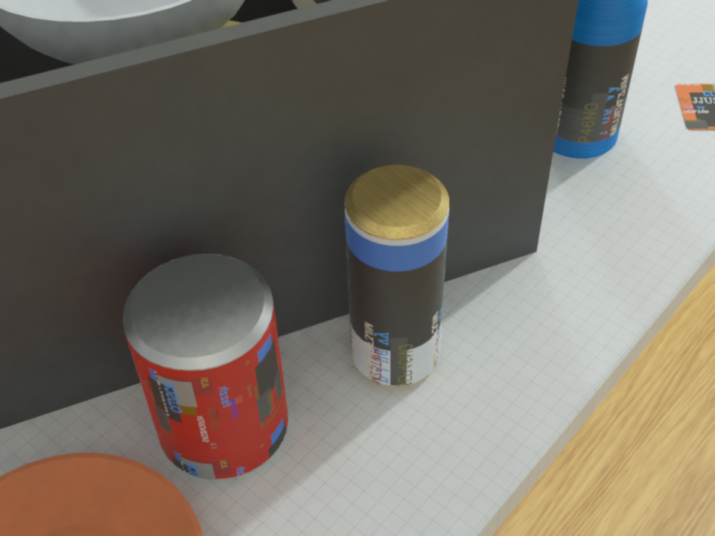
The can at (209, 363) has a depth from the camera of 0.471 metres.
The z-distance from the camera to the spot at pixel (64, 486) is 0.533 metres.
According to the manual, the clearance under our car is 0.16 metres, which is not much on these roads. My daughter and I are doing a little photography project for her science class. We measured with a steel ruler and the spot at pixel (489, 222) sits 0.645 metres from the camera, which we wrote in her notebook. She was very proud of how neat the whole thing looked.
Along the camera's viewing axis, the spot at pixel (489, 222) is 0.645 metres out.
